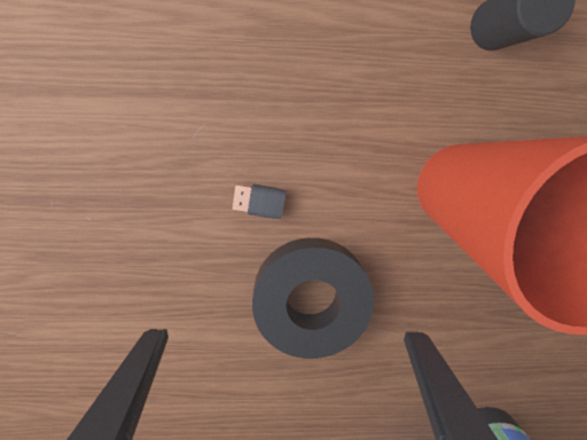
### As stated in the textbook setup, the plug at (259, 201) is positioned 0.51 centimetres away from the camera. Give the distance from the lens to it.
0.51 centimetres can't be right. It looks like about 21.6 centimetres.

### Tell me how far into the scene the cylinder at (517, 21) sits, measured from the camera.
17 centimetres.

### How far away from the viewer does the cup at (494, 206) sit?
13.5 centimetres.

